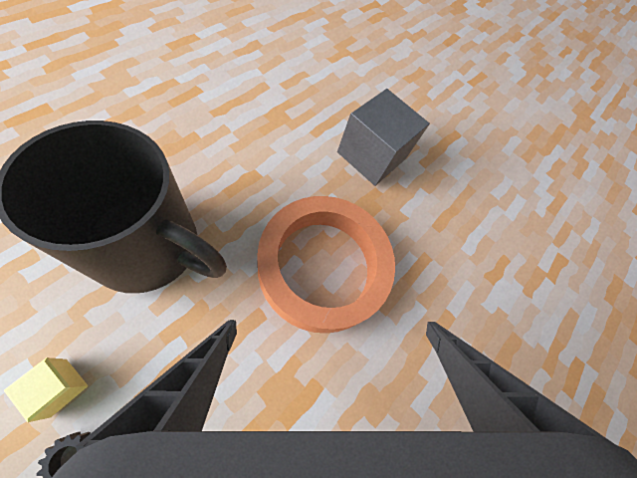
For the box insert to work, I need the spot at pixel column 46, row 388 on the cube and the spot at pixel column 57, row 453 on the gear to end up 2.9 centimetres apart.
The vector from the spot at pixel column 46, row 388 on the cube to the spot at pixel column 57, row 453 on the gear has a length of 3.7 centimetres.
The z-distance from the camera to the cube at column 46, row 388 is 17 centimetres.
